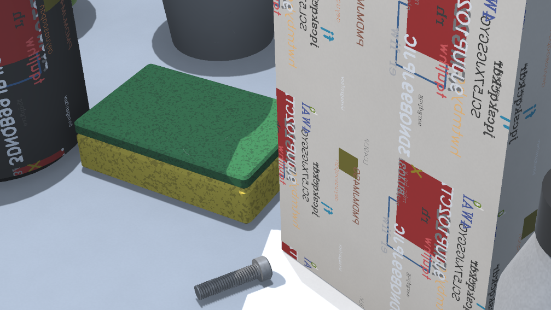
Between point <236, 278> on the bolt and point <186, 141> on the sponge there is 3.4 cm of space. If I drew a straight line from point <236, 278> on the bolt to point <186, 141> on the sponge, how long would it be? 3.4 cm
